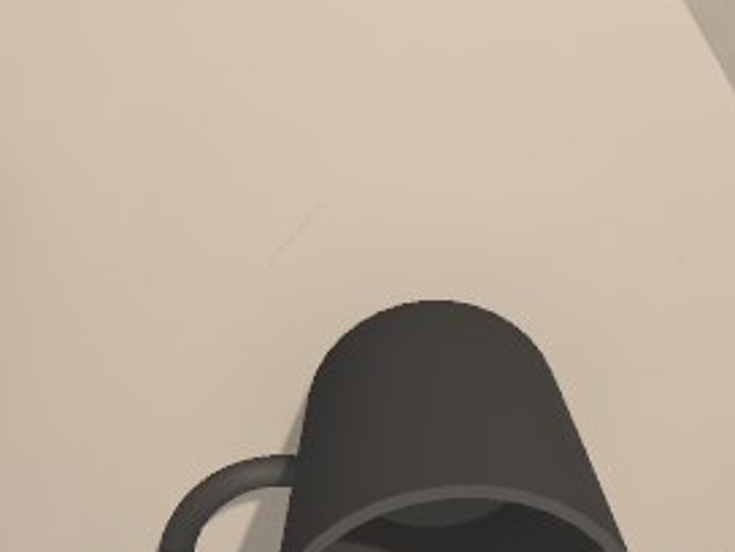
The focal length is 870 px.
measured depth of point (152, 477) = 29.7 cm
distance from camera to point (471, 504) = 29.3 cm
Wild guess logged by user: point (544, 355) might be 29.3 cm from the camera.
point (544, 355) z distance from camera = 28 cm
